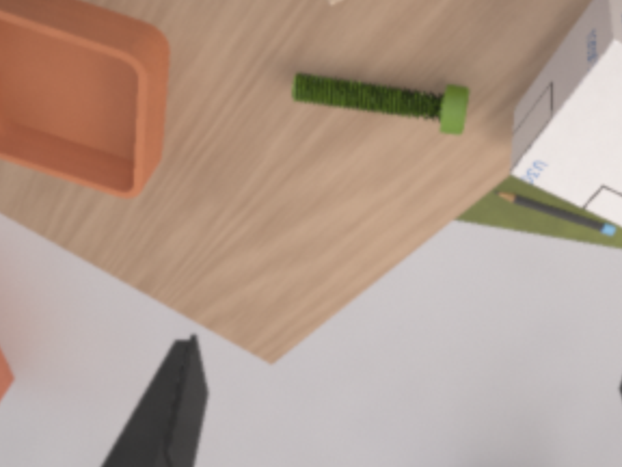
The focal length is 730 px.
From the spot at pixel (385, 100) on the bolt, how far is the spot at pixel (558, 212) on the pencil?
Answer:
Roughly 15.2cm.
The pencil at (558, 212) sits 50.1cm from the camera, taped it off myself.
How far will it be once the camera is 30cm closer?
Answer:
That comes to 20.1cm.
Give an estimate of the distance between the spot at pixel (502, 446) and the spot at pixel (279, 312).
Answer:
I get 193.1cm.
